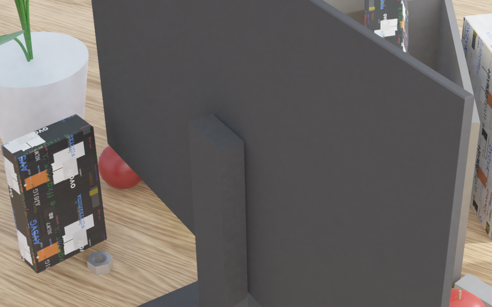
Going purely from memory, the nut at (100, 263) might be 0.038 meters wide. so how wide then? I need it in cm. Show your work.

Depth: about 120.1 cm
Edge pixels: (87, 265), (112, 260)
Apparent size = sqrt((112 - 87)^2 + (265 - 260)^2) = 25 px
Focal length: about 1050 px
Real size = depth * apparent size / focal length = 120.1 * 25 / 1050 = 2.9 cm
